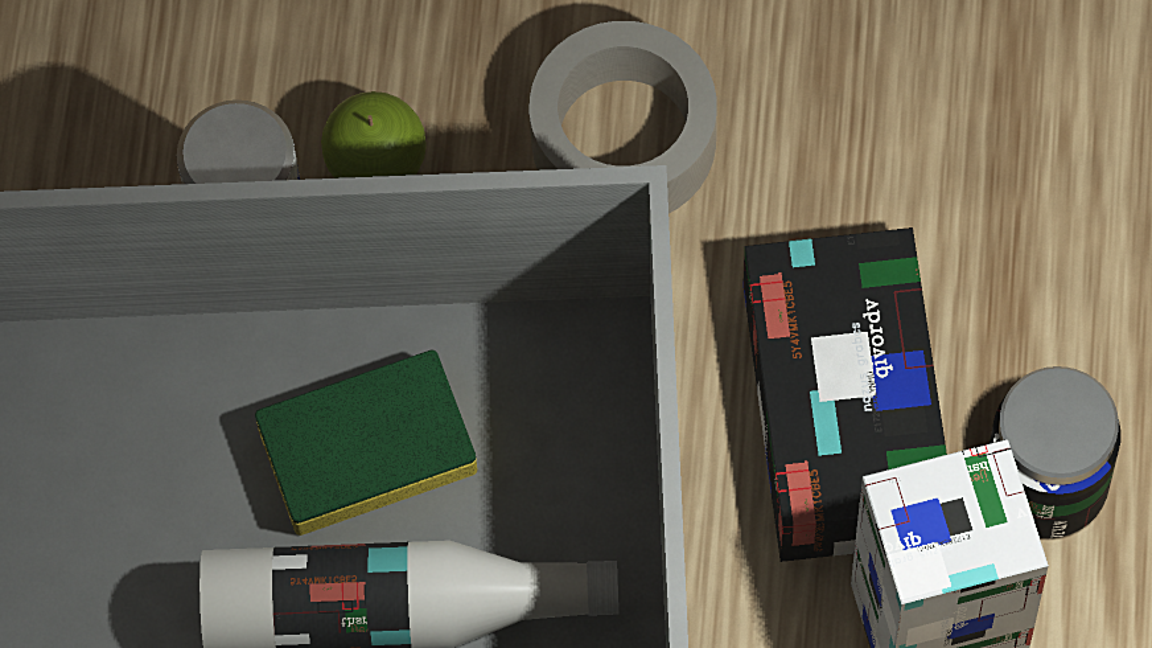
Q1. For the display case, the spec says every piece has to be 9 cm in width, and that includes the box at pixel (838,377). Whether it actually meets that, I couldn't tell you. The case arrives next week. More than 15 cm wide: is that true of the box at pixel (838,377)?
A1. nope

